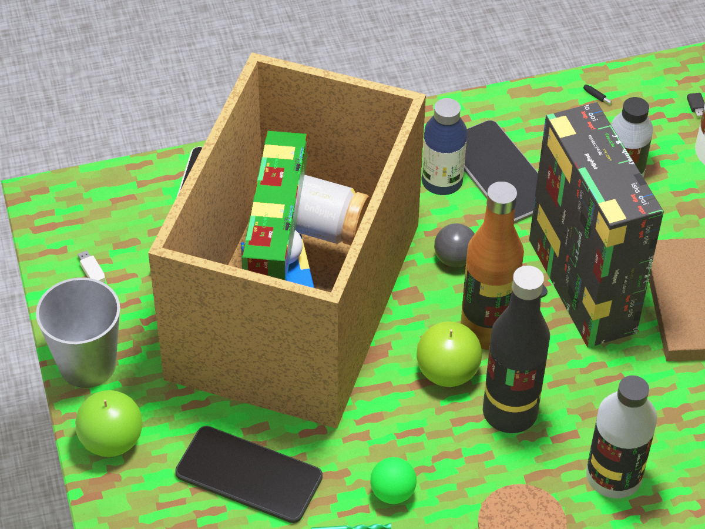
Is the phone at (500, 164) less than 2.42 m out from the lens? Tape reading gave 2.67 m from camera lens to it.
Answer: No
